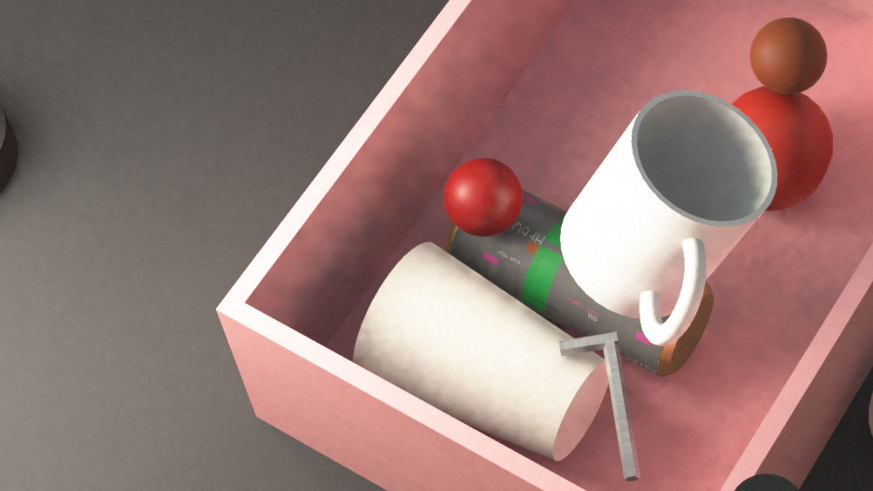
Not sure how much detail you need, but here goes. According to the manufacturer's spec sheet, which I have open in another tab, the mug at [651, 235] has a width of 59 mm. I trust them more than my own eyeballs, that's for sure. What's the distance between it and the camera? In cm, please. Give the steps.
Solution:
Real size ≈ 5.9 cm (as stated)
Edge pixels: (604, 160), (730, 251)
Size in pixels = √((730 − 604)² + (251 − 160)²) = 155 px
Focal length ≈ 2360 px
Depth = focal length × real size / size in pixels = 2360 × 5.9 / 155 = 89.8 cm
